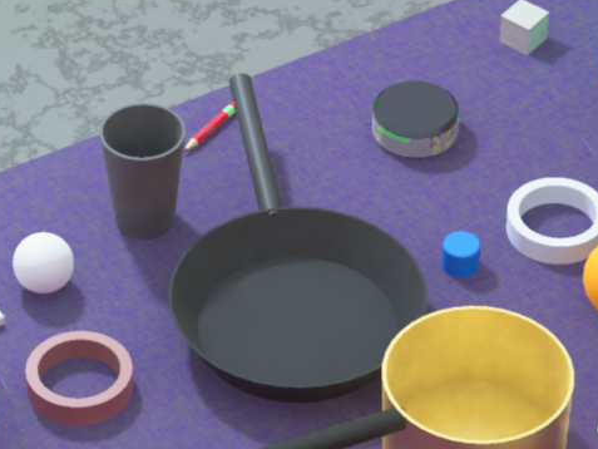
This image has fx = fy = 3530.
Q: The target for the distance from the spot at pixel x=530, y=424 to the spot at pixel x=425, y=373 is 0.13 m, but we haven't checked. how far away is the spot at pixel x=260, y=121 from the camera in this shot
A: It's 3.42 m away.
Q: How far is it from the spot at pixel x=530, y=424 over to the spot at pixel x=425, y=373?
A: roughly 0.11 m
